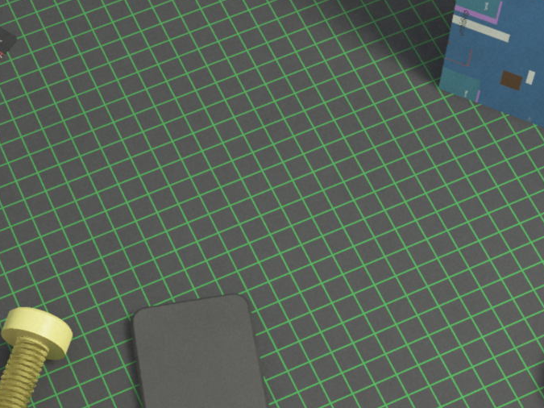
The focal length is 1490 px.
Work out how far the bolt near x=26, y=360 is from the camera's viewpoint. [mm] Maybe 821 millimetres.
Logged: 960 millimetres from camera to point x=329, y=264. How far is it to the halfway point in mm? That would be 480 millimetres.
